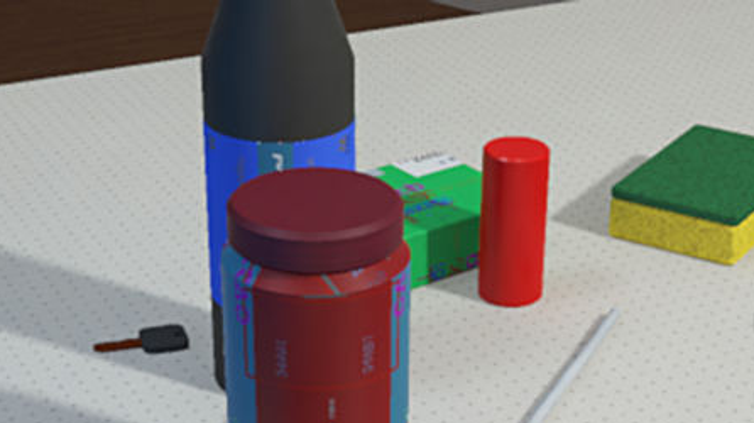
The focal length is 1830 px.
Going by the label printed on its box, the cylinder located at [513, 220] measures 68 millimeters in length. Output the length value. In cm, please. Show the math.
Real size: about 6.8 cm (your figure)
There's nothing to calculate: the length is 6.8 cm.
